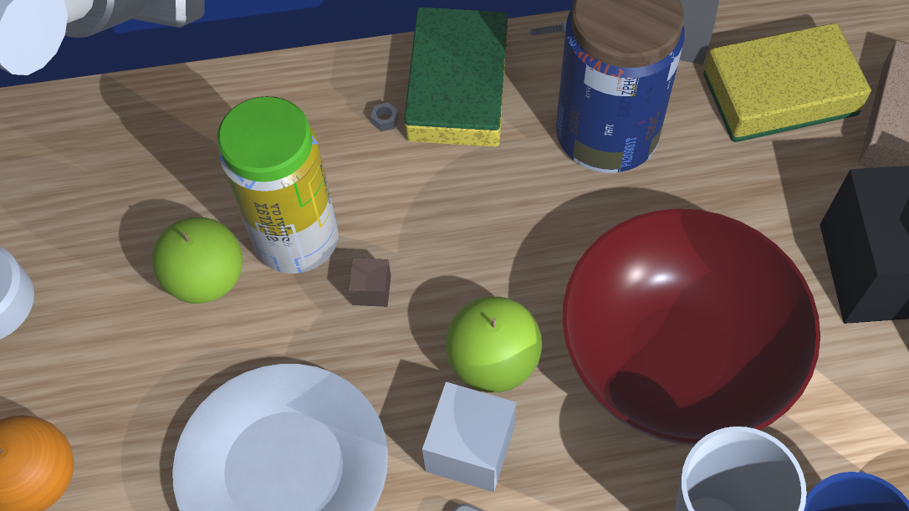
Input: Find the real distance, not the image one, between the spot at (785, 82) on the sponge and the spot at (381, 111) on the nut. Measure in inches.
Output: About 12.7 inches.
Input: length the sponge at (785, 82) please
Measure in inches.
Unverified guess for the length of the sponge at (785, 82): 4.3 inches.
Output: About 4.6 inches.
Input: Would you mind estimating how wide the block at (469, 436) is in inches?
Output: About 2.1 inches.
